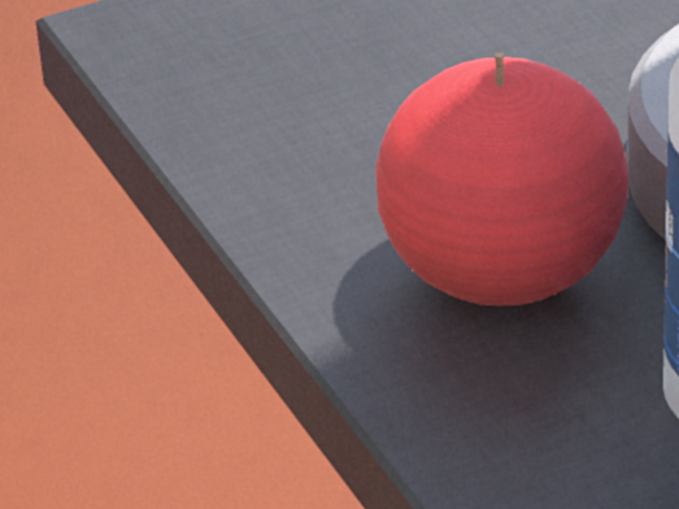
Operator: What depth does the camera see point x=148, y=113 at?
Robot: Roughly 100.6 centimetres
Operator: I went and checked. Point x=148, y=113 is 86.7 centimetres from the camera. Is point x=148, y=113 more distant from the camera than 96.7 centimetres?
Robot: No
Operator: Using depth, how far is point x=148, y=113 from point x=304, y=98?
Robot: Roughly 4.4 centimetres
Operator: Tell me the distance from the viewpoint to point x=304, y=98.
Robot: Roughly 86.9 centimetres
